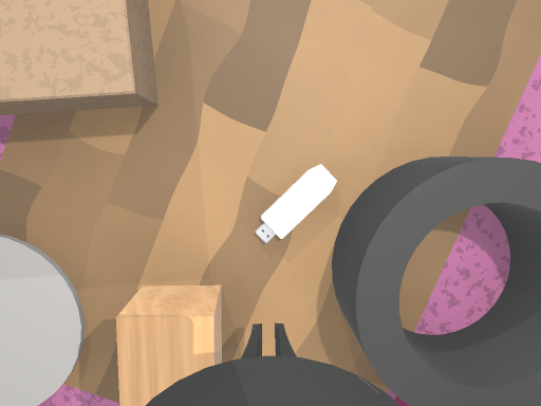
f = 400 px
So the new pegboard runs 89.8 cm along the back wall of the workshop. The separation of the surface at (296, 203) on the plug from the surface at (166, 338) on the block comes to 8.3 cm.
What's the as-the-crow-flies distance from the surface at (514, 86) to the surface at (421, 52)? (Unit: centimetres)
5
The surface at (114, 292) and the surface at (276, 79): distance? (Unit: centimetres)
13.1
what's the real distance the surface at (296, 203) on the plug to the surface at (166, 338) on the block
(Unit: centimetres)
8.3
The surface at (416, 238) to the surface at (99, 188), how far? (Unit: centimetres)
14.6
